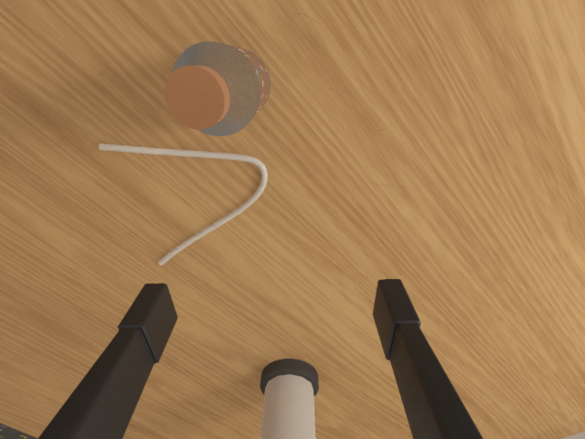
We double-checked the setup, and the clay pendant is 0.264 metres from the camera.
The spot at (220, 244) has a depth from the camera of 0.338 metres.
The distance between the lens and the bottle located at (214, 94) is 0.144 metres.
